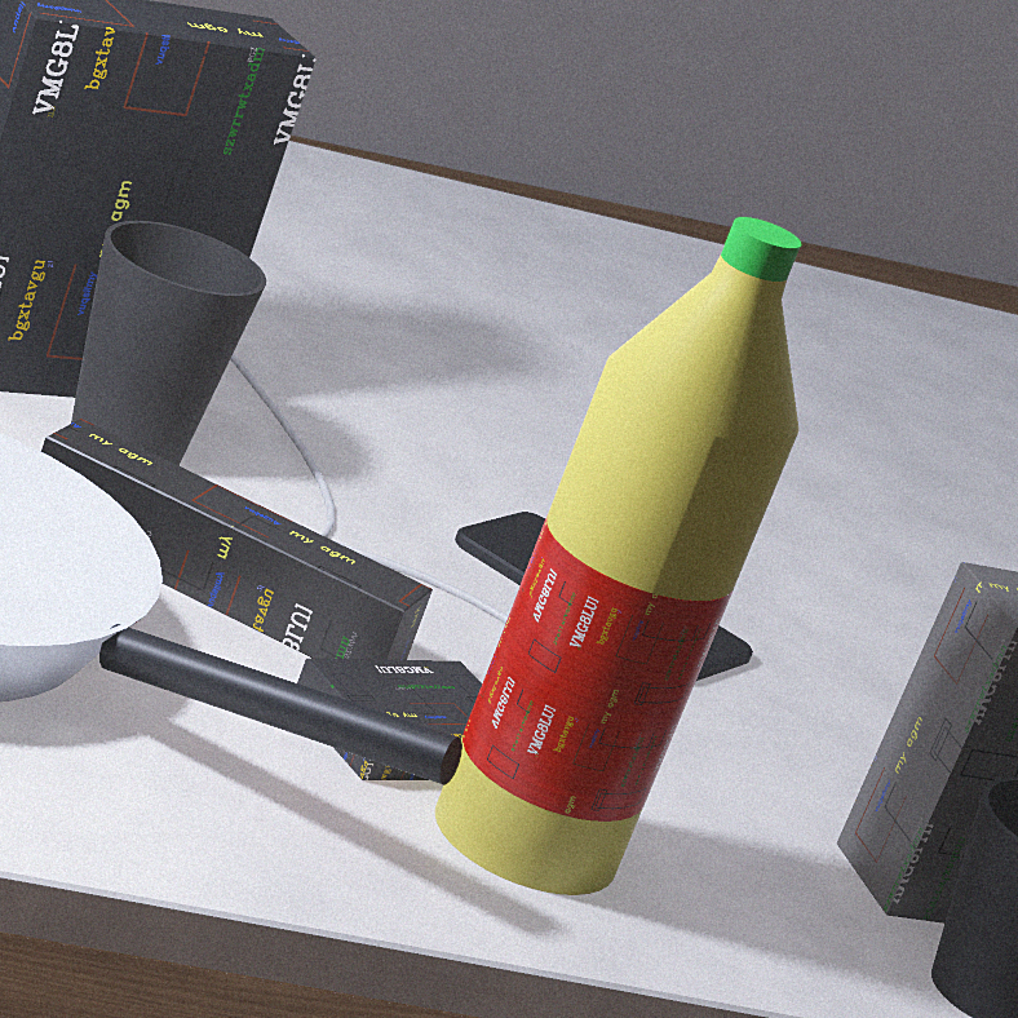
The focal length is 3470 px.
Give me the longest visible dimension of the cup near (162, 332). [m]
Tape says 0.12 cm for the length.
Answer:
I think there's been a mix-up: it looks like 0.12 metres, not 0.12 cm.
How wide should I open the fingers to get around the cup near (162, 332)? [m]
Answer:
0.08 metres
